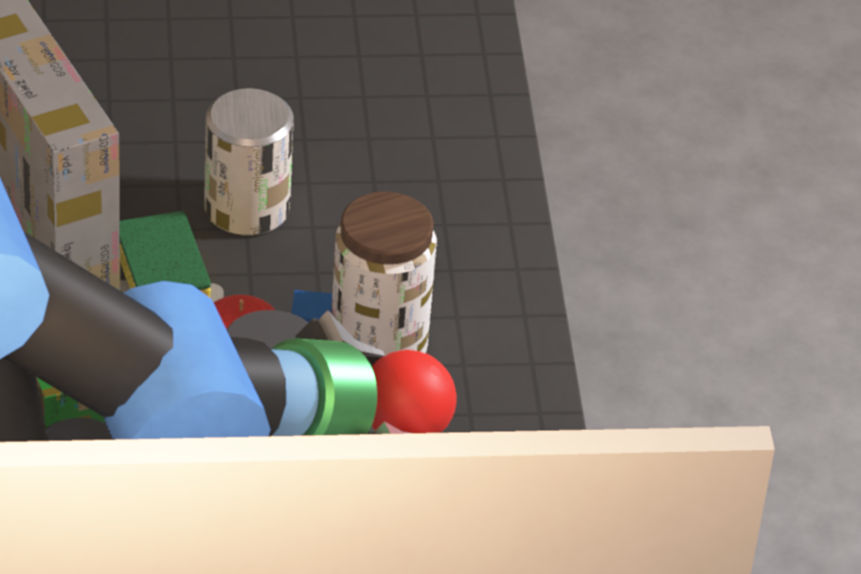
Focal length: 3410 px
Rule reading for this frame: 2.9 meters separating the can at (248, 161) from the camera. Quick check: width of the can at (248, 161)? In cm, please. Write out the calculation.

Distance = 290.0 cm (given)
Opposite edges: (206, 161), (291, 163)
Apparent size = sqrt((291 - 206)^2 + (163 - 161)^2) = 85 px
Physical size = distance * apparent size / focal length = 290.0 * 85 / 3410 = 7.2 cm
